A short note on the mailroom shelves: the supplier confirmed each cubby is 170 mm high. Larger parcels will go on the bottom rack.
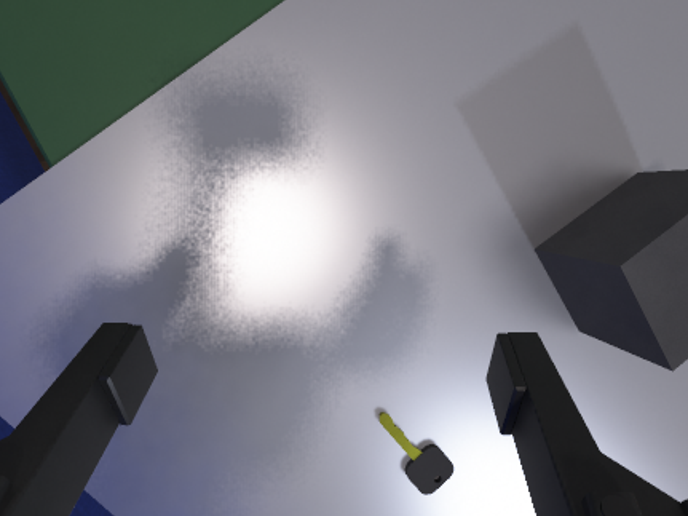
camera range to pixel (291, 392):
209 mm.
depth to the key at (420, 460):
223 mm.
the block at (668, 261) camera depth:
172 mm.
